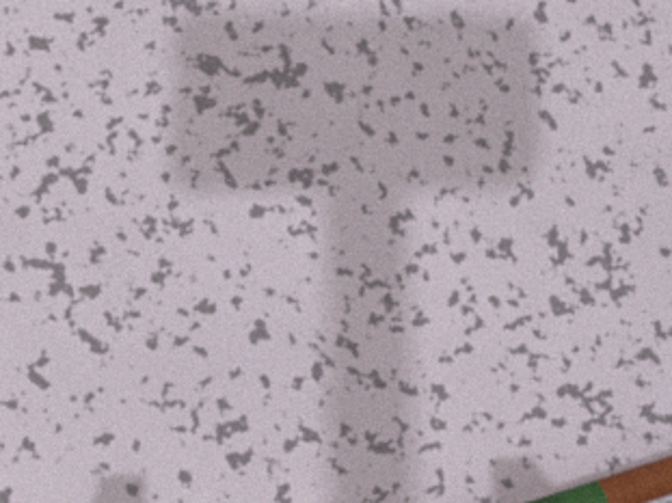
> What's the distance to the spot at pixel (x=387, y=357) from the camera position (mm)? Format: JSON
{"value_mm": 234}
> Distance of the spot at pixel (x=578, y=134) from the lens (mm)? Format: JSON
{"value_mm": 255}
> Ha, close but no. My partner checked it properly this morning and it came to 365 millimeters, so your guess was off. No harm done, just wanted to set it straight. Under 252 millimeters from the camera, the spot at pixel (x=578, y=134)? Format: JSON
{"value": false}
